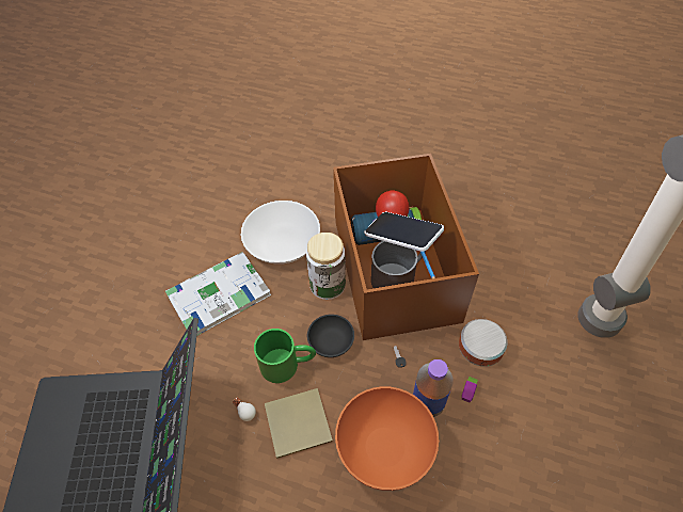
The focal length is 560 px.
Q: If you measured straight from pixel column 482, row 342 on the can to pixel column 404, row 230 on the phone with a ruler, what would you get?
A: approximately 250 millimeters
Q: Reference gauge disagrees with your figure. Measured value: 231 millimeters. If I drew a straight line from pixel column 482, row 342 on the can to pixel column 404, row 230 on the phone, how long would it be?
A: 231 millimeters
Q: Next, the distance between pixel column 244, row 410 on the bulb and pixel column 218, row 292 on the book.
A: approximately 242 millimeters
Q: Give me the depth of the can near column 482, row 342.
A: approximately 942 millimeters
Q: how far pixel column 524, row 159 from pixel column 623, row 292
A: approximately 452 millimeters
